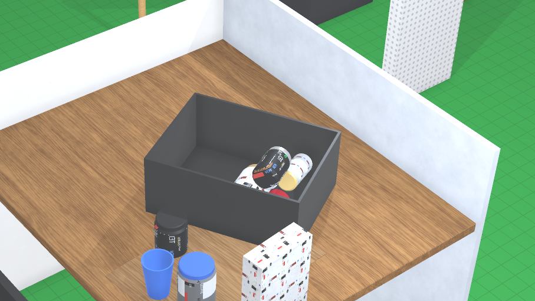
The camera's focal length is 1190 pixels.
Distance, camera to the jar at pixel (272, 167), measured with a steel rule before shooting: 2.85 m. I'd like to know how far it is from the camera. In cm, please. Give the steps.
Depth ≈ 285.0 cm (given)
Answer: 285.0 cm
